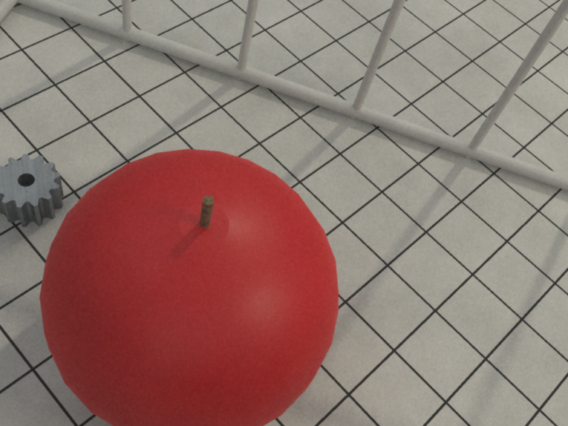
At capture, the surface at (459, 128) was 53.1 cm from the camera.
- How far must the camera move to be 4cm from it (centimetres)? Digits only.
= 49.1
